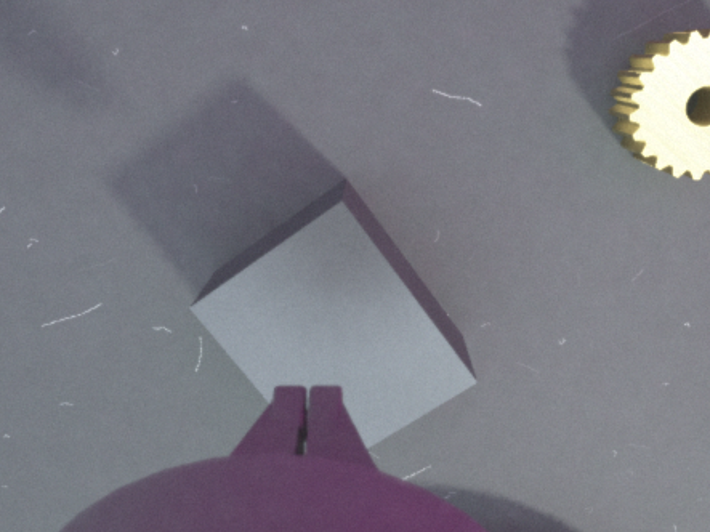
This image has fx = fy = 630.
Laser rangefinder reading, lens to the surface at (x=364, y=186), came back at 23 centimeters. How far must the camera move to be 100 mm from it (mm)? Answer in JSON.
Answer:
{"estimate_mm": 130}
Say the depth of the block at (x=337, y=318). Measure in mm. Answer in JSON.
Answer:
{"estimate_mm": 209}
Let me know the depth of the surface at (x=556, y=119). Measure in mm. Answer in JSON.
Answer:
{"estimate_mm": 220}
